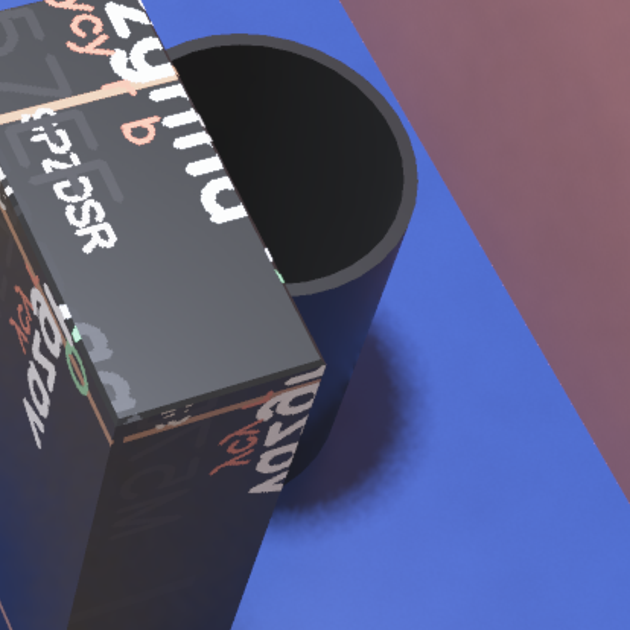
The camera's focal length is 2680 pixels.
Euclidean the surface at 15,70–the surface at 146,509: 77 mm
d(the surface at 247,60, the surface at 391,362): 97 mm
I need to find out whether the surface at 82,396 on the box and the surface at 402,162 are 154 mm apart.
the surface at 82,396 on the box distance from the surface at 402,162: 150 mm
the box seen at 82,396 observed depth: 428 mm
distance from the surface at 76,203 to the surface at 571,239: 206 mm
